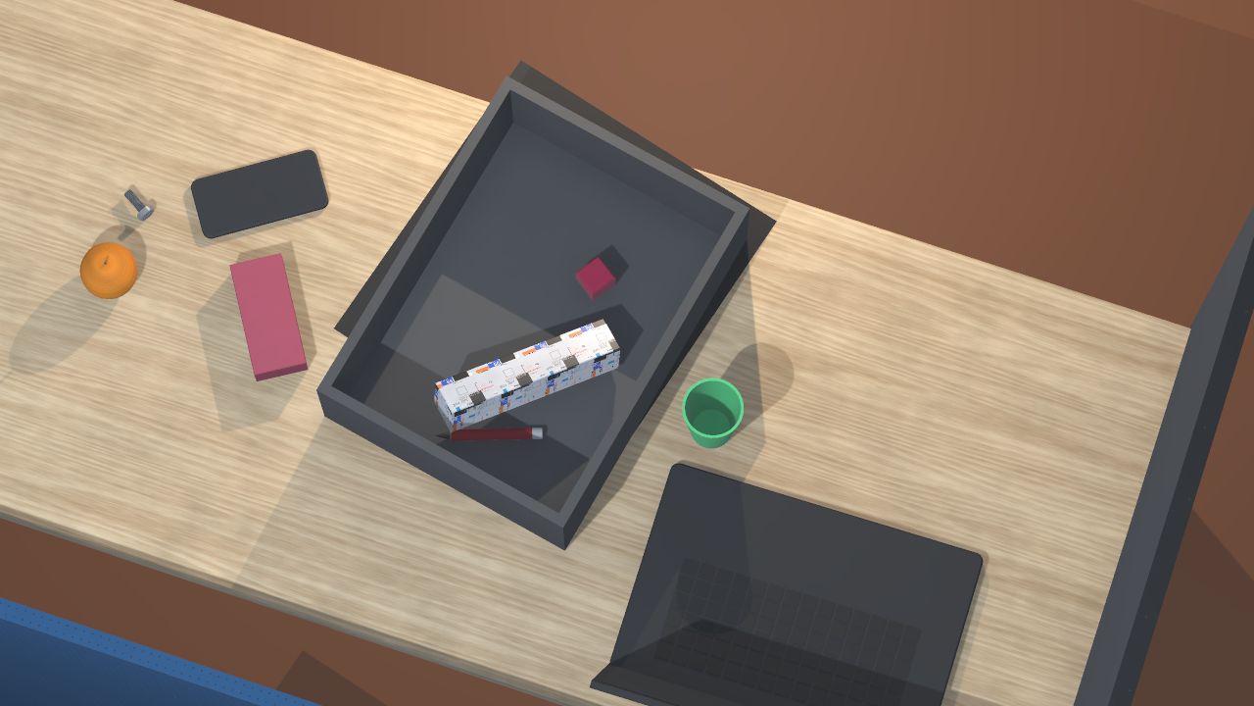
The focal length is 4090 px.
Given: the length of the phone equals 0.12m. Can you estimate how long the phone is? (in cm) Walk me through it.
Real size ≈ 12.0 cm, as given
There's nothing to calculate: the length is 12.0 cm.
